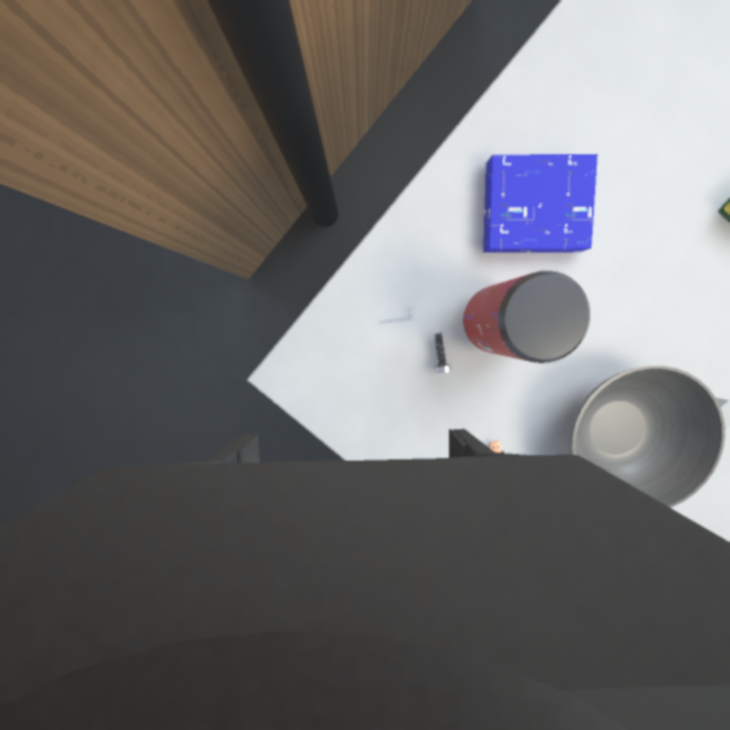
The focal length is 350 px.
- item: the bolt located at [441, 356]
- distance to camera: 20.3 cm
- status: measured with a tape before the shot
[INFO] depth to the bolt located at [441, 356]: 20.3 cm
